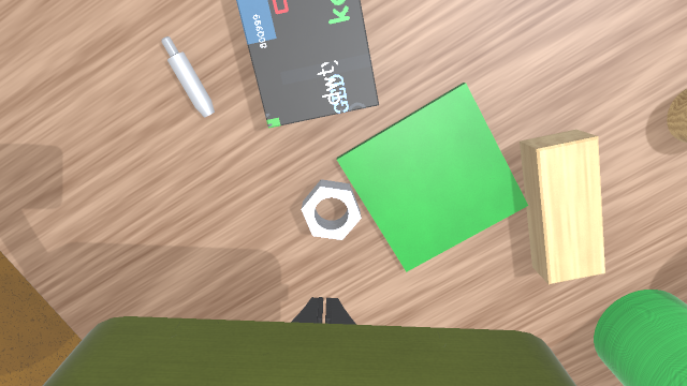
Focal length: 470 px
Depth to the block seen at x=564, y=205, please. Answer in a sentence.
It's about 27.8cm away.
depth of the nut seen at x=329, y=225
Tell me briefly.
Maybe 29.7cm.
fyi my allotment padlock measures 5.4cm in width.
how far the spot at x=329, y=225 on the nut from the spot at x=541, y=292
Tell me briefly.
~15.5cm
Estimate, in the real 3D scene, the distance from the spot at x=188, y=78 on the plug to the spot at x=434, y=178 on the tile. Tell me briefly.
About 15.7cm, straight-line.
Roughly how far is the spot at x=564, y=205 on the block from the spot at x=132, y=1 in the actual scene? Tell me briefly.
27.4cm or so.
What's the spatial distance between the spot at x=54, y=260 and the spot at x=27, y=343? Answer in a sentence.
They're about 27.4cm apart.
